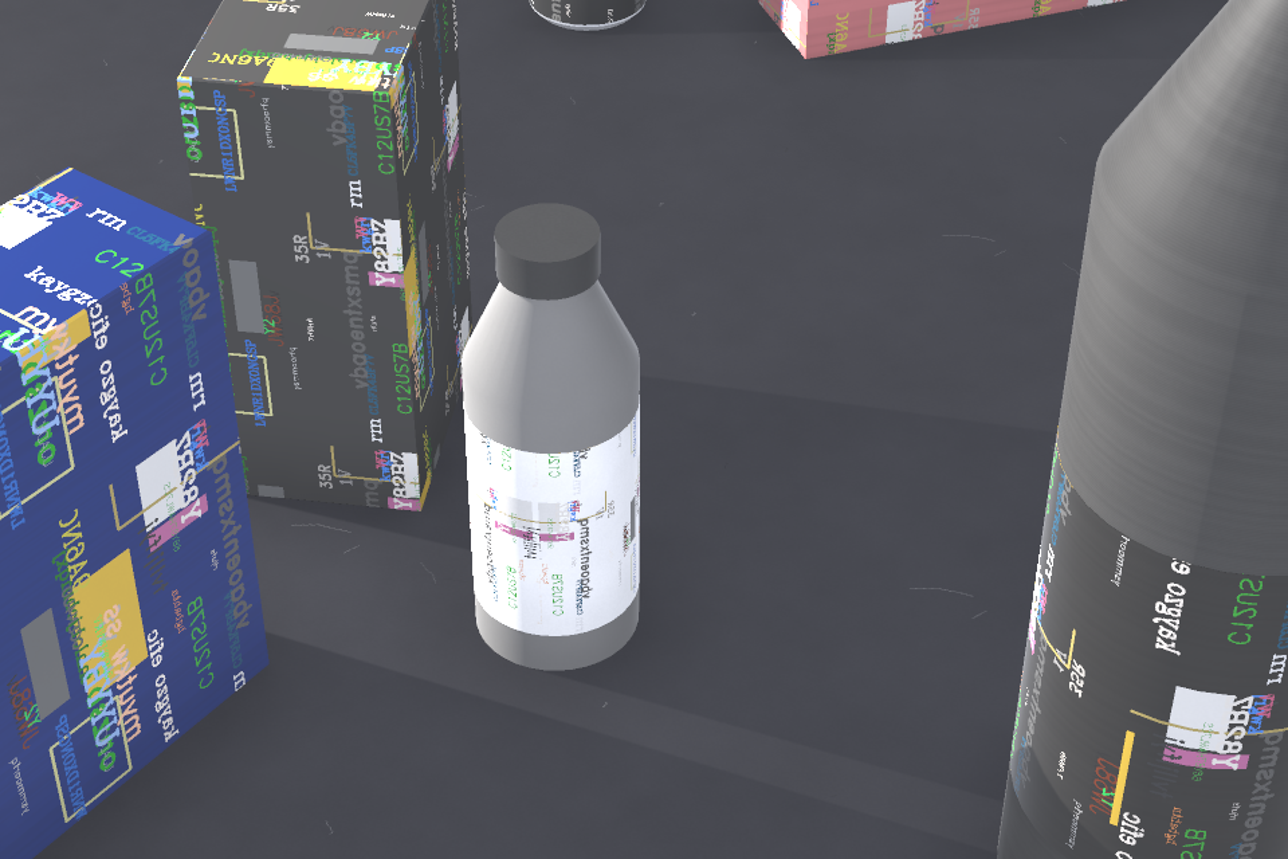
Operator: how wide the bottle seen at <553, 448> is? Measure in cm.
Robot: about 5.1 cm
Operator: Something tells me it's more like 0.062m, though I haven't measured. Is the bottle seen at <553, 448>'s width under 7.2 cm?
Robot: yep
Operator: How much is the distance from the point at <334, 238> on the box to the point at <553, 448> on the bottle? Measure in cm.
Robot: about 10.7 cm
